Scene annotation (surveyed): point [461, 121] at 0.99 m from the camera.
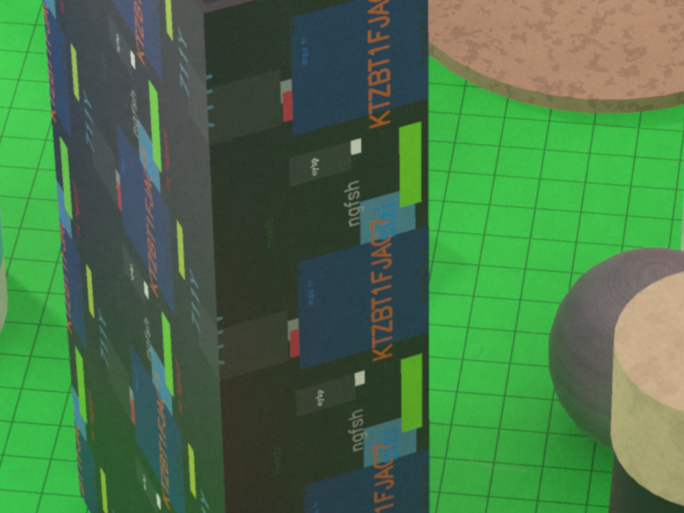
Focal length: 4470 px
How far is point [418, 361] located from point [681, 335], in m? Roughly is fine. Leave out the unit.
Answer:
0.2
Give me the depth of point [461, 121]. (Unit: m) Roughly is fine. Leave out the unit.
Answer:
0.99
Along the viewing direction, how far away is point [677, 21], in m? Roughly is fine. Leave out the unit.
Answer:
1.01
